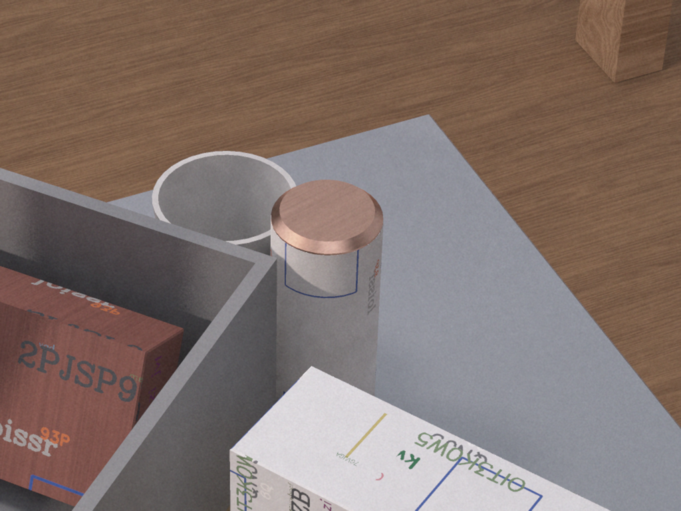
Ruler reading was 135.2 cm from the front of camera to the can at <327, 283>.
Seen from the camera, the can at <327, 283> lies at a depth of 135.2 cm.
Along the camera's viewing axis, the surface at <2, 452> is 138.3 cm out.
